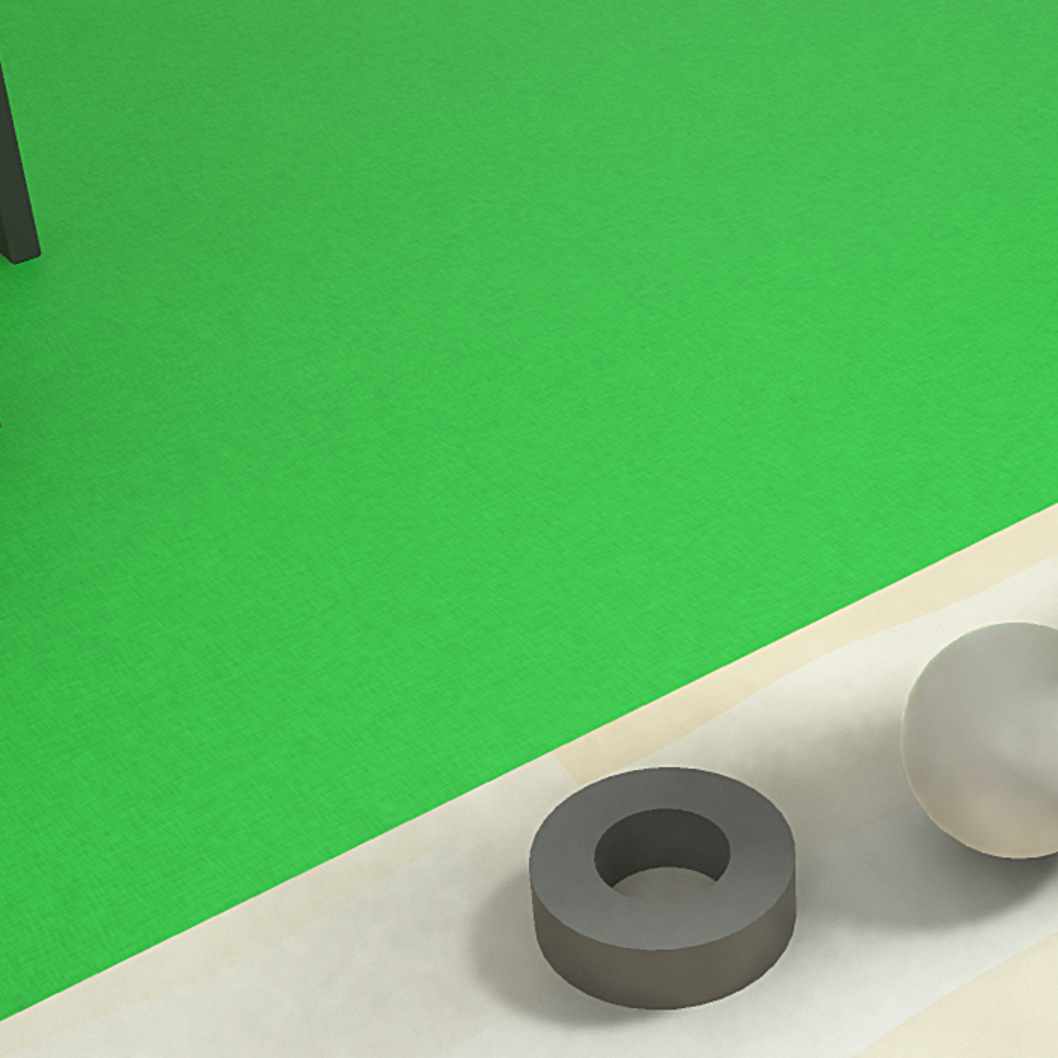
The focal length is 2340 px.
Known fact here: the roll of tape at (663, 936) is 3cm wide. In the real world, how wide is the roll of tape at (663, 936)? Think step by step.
Physical size ≈ 3.0 cm, as given
No estimate is needed, so the answer is 3.0 cm.
